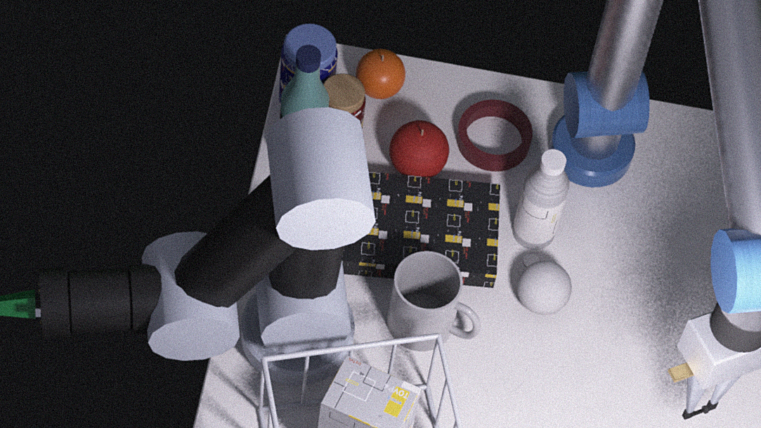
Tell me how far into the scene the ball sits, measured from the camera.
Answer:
I'd estimate 2.43 metres.
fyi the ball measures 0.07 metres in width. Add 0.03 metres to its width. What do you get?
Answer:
It works out to 0.1 metres.
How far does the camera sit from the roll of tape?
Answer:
2.75 metres from the camera.
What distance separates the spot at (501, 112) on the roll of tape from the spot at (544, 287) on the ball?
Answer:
I get 0.32 metres.
